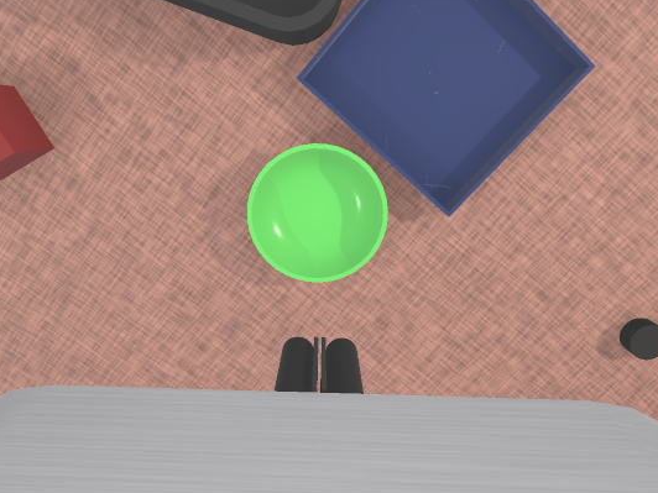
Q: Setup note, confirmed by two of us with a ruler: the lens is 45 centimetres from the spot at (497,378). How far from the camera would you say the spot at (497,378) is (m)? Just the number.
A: 0.45
